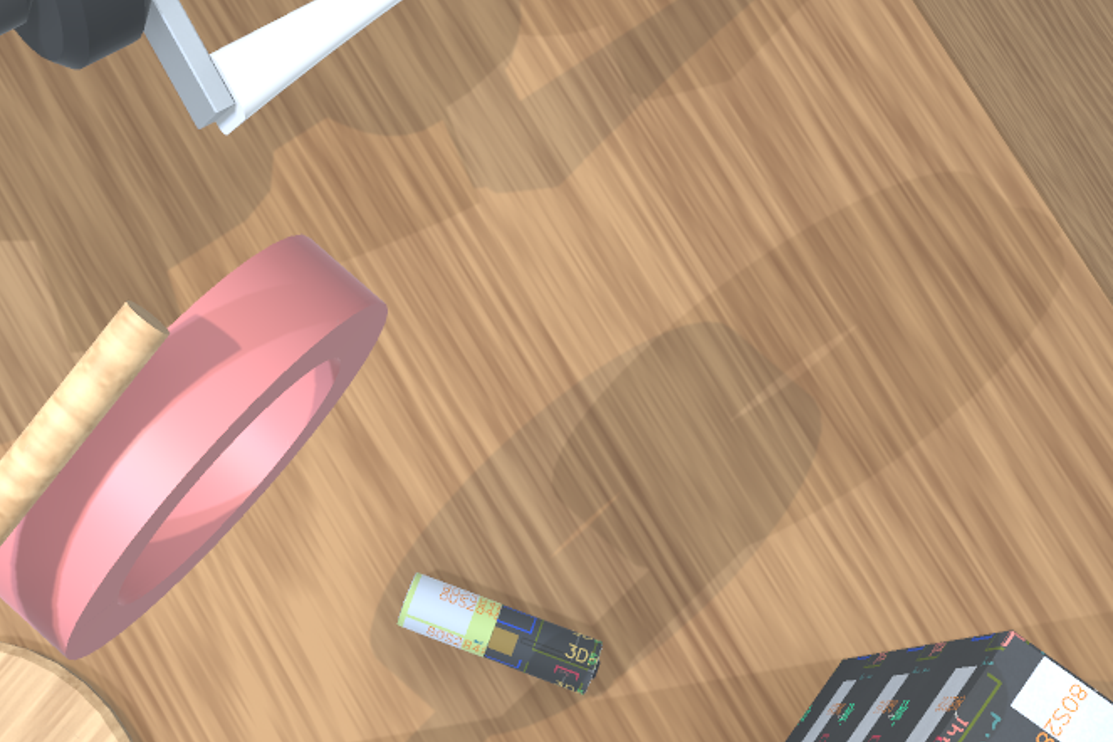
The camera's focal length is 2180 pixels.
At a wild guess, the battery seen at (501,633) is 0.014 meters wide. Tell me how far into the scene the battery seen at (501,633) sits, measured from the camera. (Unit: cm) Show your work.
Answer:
Real size: about 1.7 cm
Edge pixels: (492, 659), (511, 608)
Size in pixels = sqrt((511 - 492)^2 + (659 - 608)^2) = 54 px
Distance from the camera = focal length * real size / size in pixels = 2180 * 1.7 / 54 = 68.6 cm
